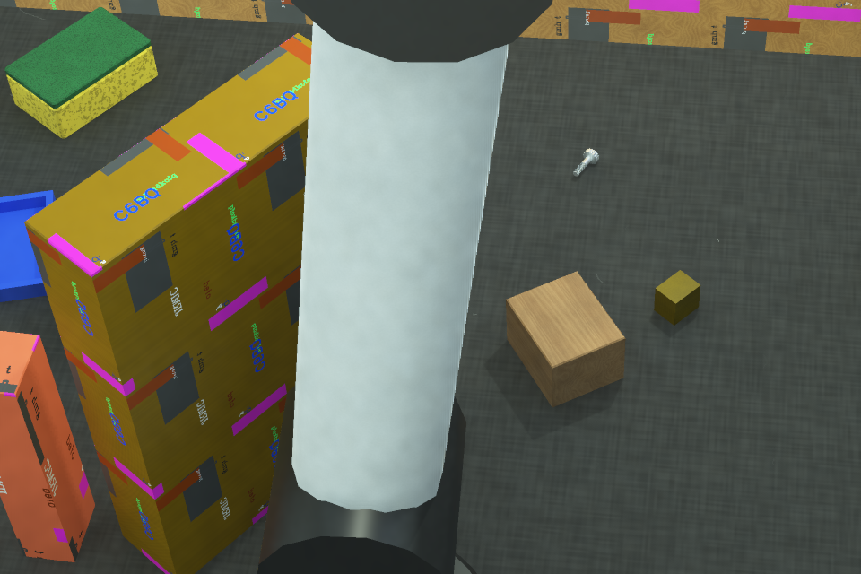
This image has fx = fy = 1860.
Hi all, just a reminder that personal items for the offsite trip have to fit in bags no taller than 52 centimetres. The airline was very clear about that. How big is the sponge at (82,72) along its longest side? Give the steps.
Distance: about 149.3 cm
Edges: (24, 109), (139, 33)
Size in the image = sqrt((139 - 24)^2 + (109 - 33)^2) = 138 px
True size = distance * size in the image / focal length = 149.3 * 138 / 1860 = 11.1 cm
